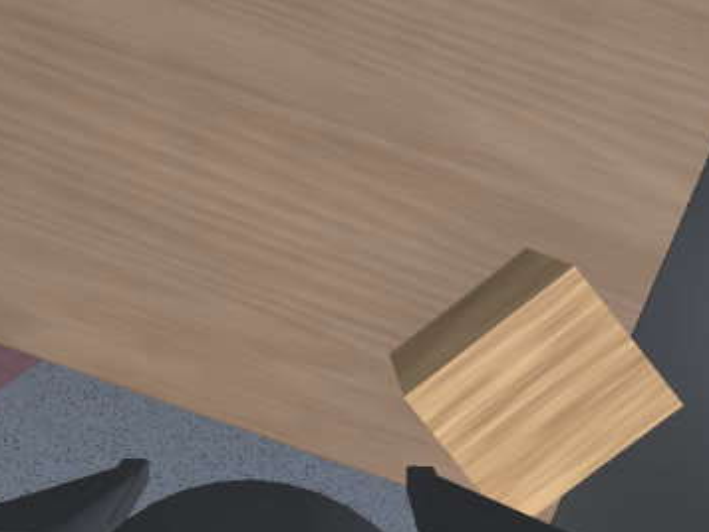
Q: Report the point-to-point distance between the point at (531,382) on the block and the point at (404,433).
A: Just about 7.1 cm.
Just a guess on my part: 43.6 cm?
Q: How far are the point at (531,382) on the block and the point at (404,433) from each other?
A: 7.1 cm or so.
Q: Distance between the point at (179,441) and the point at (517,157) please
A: The distance is about 58 cm.
